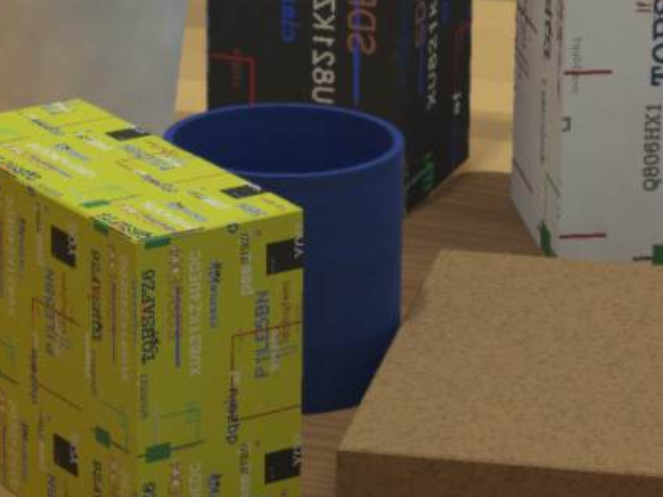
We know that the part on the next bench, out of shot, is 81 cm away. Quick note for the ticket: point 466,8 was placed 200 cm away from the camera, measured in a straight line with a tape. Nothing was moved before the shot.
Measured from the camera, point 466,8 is 200 cm away.
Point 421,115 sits 195.4 cm from the camera.
